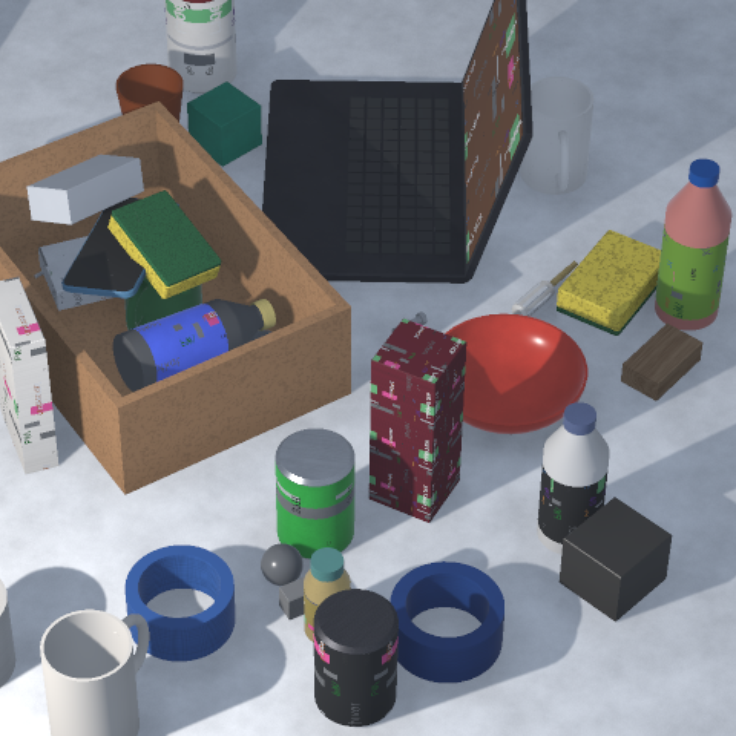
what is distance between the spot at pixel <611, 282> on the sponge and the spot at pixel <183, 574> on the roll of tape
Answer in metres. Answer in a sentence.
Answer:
The distance from the spot at pixel <611, 282> on the sponge to the spot at pixel <183, 574> on the roll of tape is 0.58 metres.
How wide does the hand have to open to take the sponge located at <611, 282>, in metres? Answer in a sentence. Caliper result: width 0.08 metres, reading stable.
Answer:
In reality, the sponge located at <611, 282> is 0.08 metres wide.
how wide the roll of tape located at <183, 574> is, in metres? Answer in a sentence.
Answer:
The physical width of the roll of tape located at <183, 574> comes out to 0.09 metres.
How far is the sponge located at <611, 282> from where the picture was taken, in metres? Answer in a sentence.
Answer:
The sponge located at <611, 282> sits 2.64 metres from the camera.
